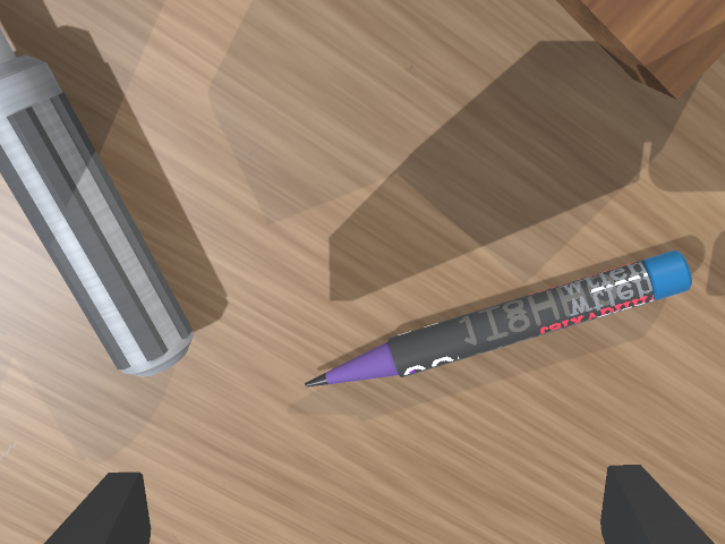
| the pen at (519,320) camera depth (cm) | 19.5 |
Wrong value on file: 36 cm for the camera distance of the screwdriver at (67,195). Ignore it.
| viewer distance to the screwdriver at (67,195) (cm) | 17.3 |
